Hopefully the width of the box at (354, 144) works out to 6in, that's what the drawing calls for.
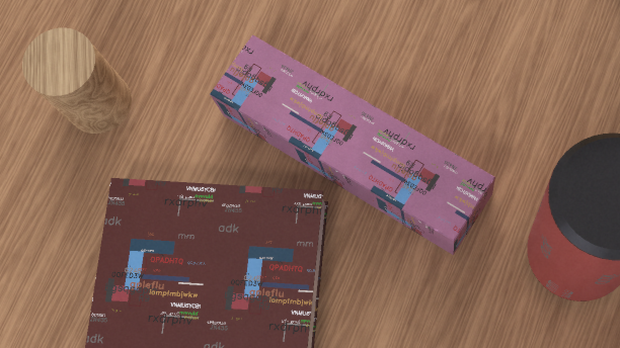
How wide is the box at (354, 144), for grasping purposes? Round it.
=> 2in
